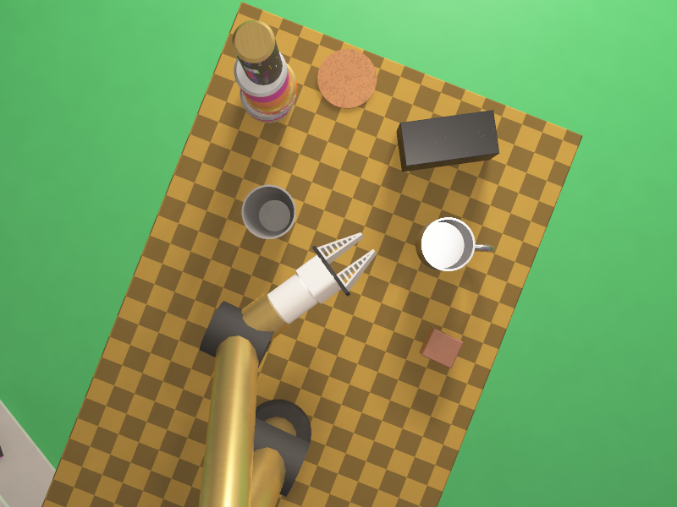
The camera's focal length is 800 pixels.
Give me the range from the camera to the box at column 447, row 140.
120.9cm

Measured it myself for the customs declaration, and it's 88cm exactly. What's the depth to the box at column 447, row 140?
88cm

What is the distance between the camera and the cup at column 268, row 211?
93.7cm

